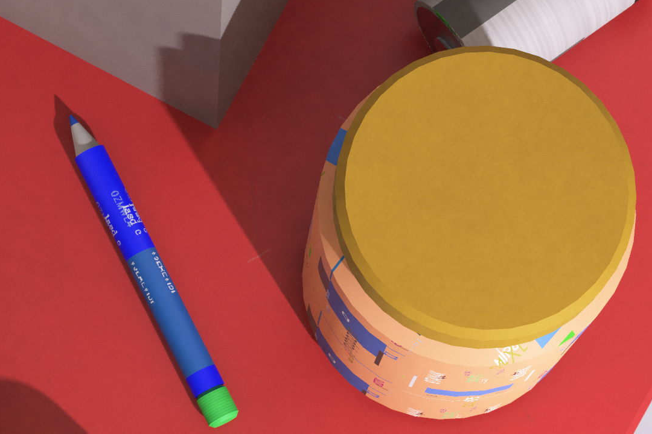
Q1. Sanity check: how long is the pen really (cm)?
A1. 8.9

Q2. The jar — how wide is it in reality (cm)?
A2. 7.1

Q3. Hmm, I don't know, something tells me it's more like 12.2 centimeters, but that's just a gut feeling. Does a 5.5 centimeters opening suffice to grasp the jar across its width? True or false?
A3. false

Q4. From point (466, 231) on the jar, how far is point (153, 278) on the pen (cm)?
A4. 12.4

